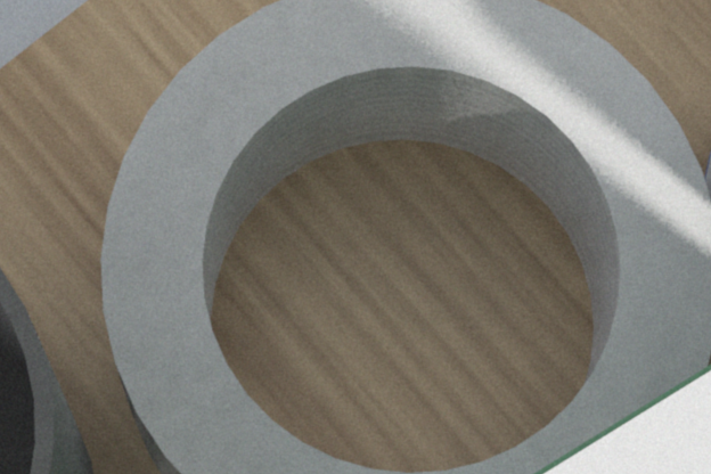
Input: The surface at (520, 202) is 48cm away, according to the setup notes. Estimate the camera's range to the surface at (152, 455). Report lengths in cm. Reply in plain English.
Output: The z-distance from the camera to the surface at (152, 455) is 45.9 centimeters.
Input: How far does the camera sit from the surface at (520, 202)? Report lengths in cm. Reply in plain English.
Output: The range from the camera to the surface at (520, 202) is 48 centimeters.
